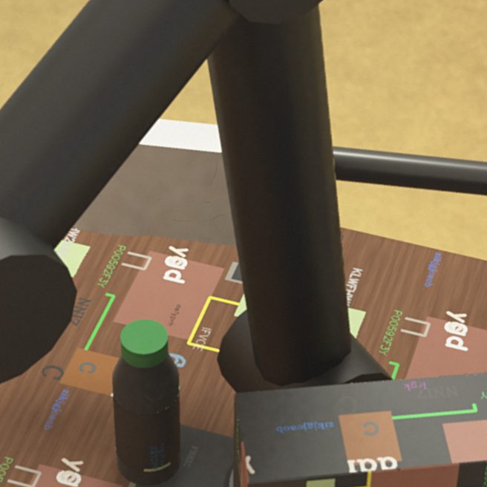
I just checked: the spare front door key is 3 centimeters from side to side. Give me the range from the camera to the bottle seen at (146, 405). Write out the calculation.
True size: about 4.2 cm
Endpoints: (113, 403), (179, 401)
Size in pixels = sqrt((179 - 113)^2 + (403 - 401)^2) = 66 px
Focal length: about 1880 px
Distance = focal length * true size / size in pixels = 1880 * 4.2 / 66 = 119.6 cm
